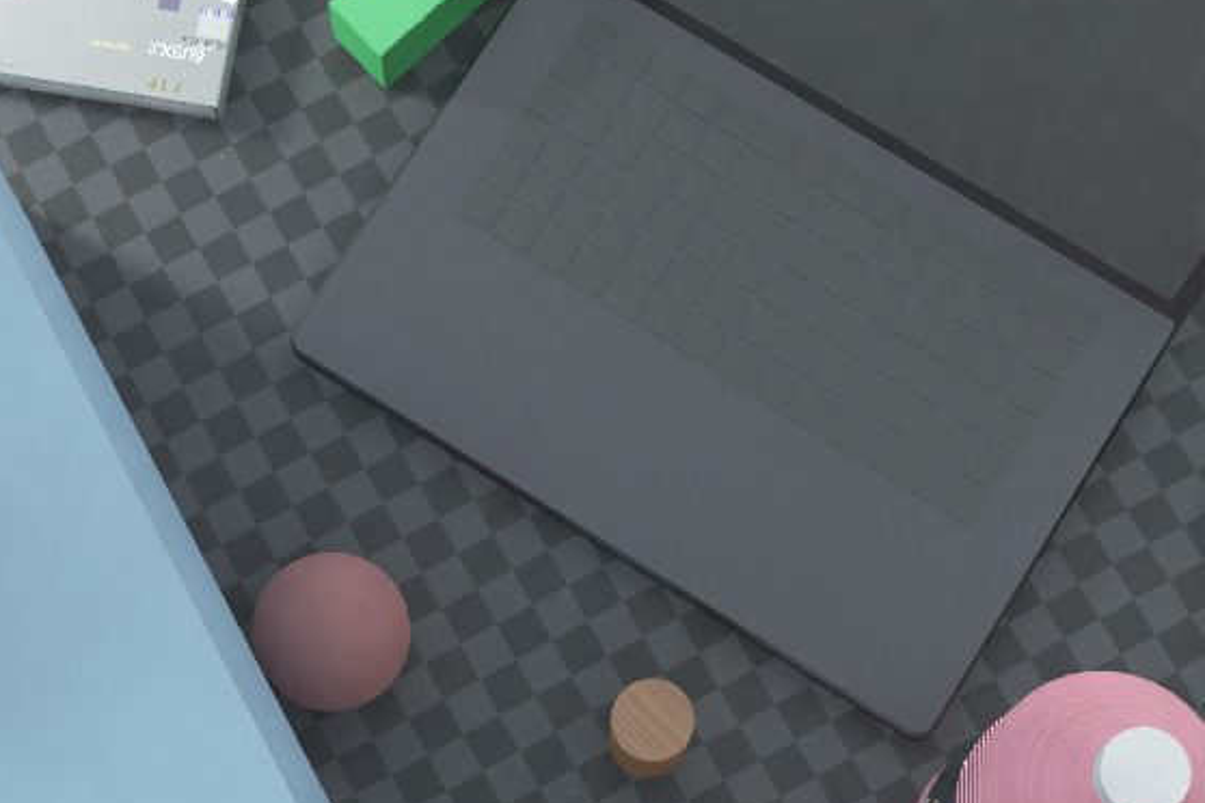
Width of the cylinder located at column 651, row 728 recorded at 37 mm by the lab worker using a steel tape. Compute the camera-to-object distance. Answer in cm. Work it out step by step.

Real size = 3.7 cm (as stated)
Edge pixels: (610, 727), (692, 727)
Apparent size = 692 − 610 = 82 px
Focal length ≈ 3250 px
Depth = focal length × real size ÷ apparent size = 3250 × 3.7 ÷ 82 = 146.6 cm
